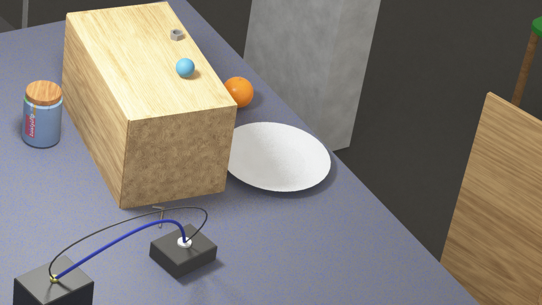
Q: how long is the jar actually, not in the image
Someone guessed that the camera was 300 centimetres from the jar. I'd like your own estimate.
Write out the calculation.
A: Distance from the camera ≈ 312.2 cm
Endpoints: (40, 147), (44, 80)
Apparent span = √((44 - 40)² + (147 - 80)²) = 67 px
Focal length ≈ 1470 px
Real span = distance from the camera × apparent span / focal length = 312.2 × 67 / 1470 = 14.2 cm
